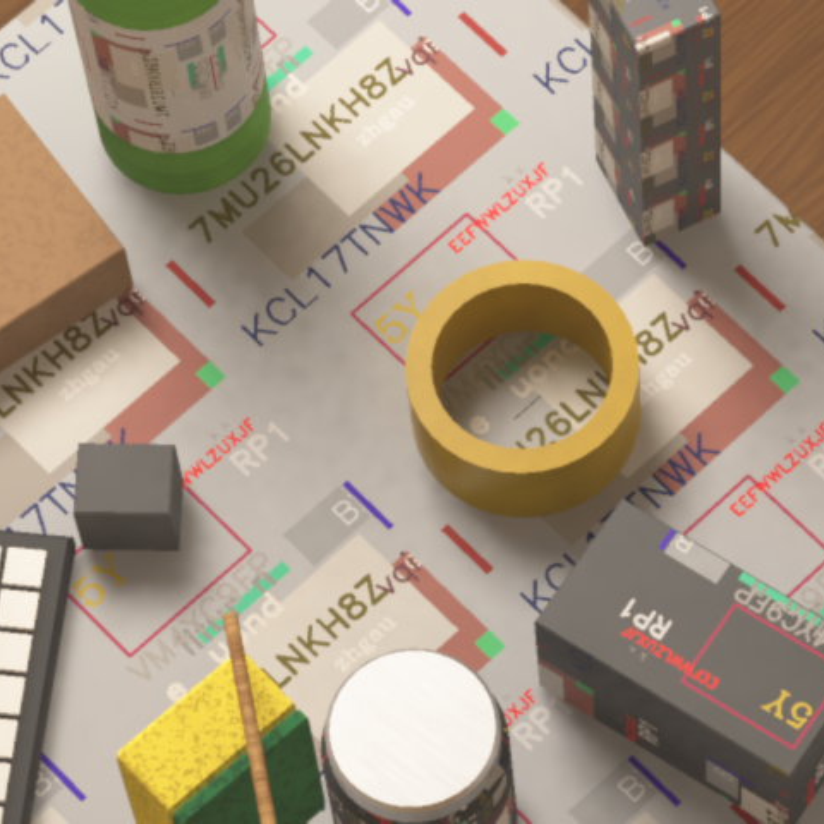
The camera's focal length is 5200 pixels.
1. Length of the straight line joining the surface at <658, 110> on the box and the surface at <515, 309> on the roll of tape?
The segment joining the surface at <658, 110> on the box and the surface at <515, 309> on the roll of tape has a length of 0.12 m.
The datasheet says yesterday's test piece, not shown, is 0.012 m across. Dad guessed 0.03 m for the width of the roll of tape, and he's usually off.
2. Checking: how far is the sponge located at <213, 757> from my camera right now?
Along the camera's viewing axis, the sponge located at <213, 757> is 1.75 m out.
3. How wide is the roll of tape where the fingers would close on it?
Measured across, the roll of tape comes to 0.1 m.
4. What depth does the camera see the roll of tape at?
Seen from the camera, the roll of tape lies at a depth of 2.21 m.
